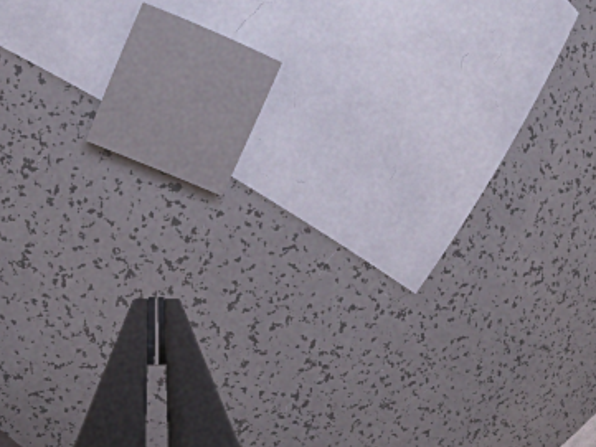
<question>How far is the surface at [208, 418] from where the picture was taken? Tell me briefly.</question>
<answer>Estimated at 0.081 m.</answer>
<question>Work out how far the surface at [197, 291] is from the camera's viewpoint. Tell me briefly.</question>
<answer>Close to 0.416 m.</answer>
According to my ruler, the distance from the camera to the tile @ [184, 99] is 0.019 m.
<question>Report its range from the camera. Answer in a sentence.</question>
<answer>It looks closer to 0.364 m, so I'd double-check that 0.019 m.</answer>
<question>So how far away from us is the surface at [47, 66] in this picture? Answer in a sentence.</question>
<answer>The camera is 0.339 m from the surface at [47, 66].</answer>
